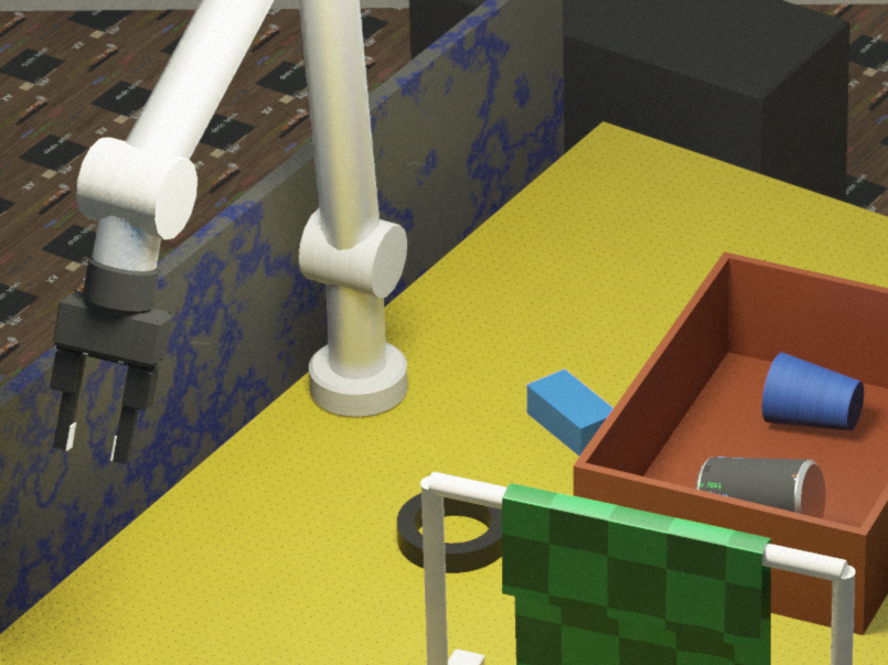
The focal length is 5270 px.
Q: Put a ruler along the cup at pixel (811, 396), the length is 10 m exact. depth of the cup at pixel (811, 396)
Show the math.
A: 10 m can't be right, so I'll go by the picture.
Actual size ≈ 10.1 cm
Edge pixels: (764, 384), (861, 412)
Size in the image = √((861 − 764)² + (412 − 384)²) = 101 px
Distance = focal length × actual size ÷ size in the image = 5270 × 10.1 ÷ 101 = 527.0 cm
